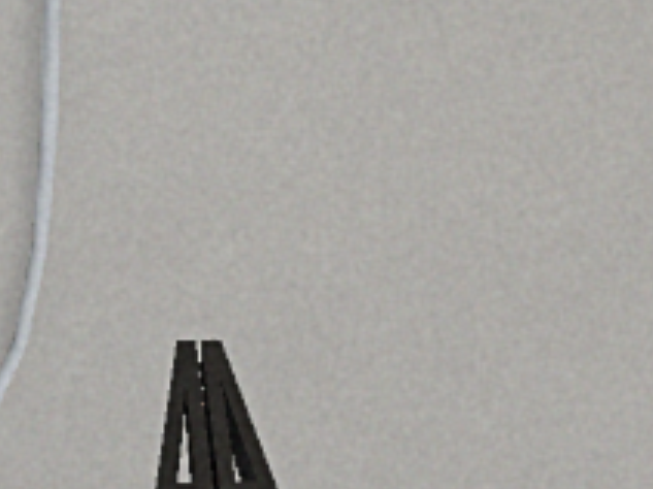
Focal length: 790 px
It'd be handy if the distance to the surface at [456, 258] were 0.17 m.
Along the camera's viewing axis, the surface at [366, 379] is 0.25 m out.
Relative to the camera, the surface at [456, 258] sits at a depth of 0.231 m.
